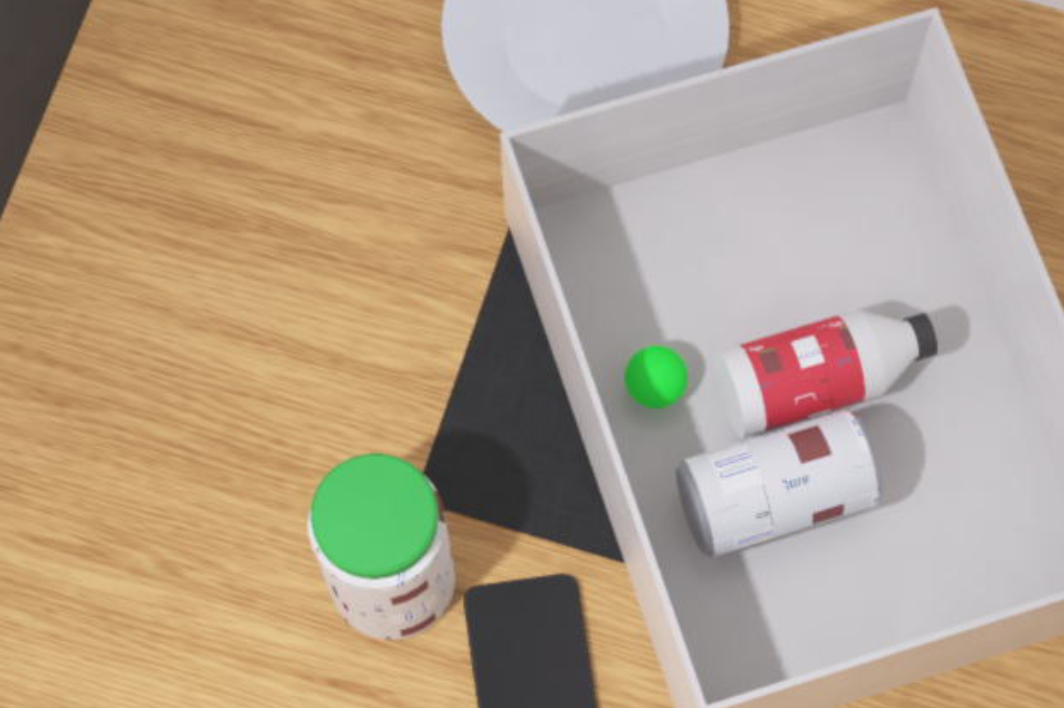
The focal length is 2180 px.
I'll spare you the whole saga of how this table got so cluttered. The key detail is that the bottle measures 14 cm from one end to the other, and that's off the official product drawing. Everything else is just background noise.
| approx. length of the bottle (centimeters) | 14 |
